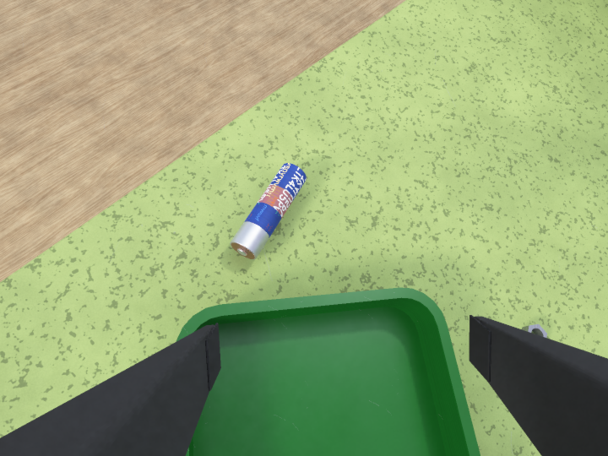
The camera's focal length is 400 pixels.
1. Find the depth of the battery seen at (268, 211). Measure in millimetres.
244
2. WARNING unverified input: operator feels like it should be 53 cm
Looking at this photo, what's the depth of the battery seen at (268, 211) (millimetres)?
244
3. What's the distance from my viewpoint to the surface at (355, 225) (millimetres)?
272
